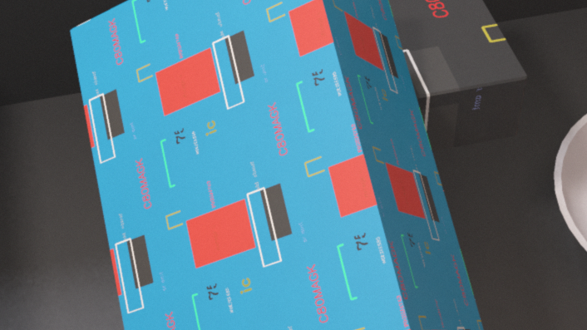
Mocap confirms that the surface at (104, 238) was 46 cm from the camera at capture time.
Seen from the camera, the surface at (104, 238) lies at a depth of 46 cm.
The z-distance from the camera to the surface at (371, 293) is 29 cm.
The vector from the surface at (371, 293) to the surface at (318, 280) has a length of 1.7 cm.
